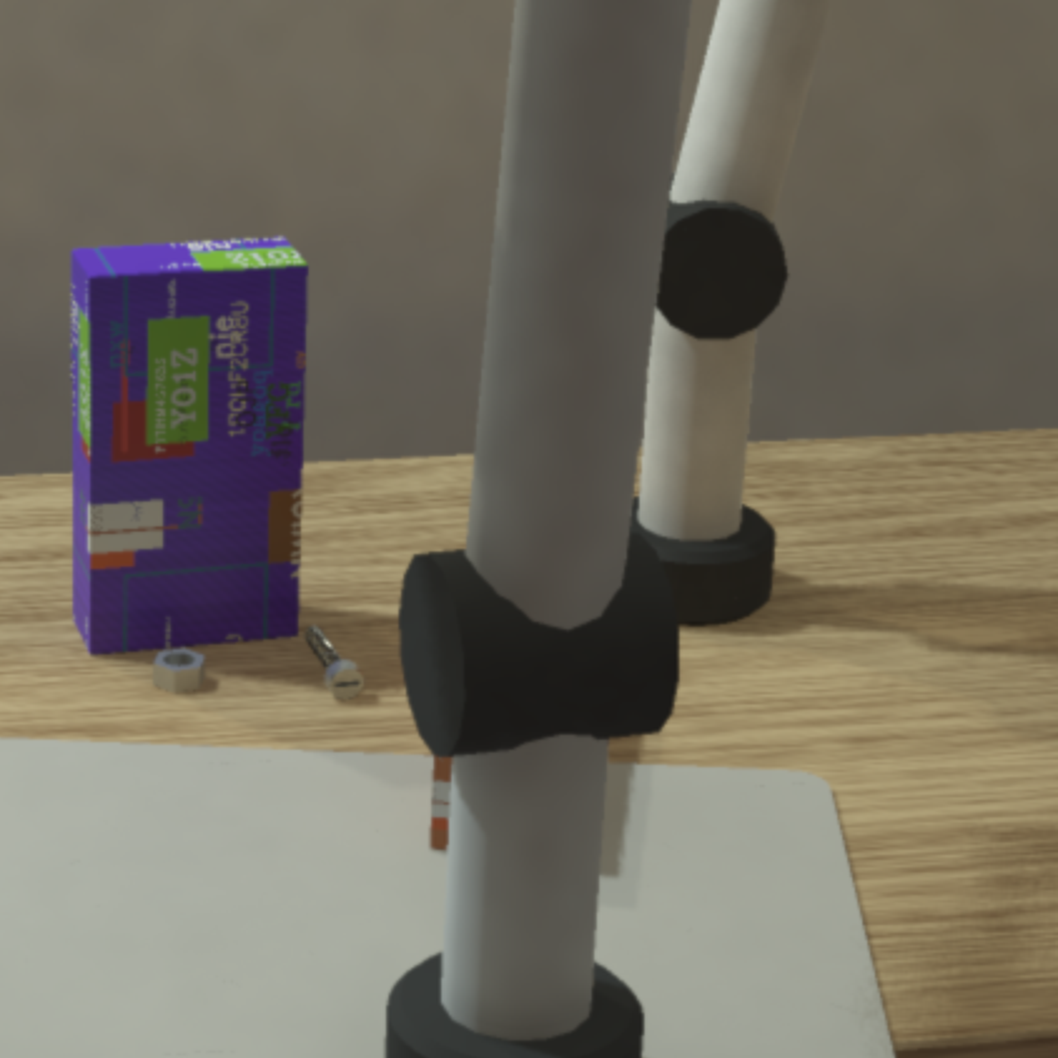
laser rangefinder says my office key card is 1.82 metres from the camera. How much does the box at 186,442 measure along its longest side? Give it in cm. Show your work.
Depth ~ 130.0 cm
Edge pixels: (190, 244), (190, 645)
Size in pixels = 645 - 244 = 401 px
Focal length ~ 3150 px
Physical size = depth * size in pixels / focal length = 130.0 * 401 / 3150 = 16.5 cm
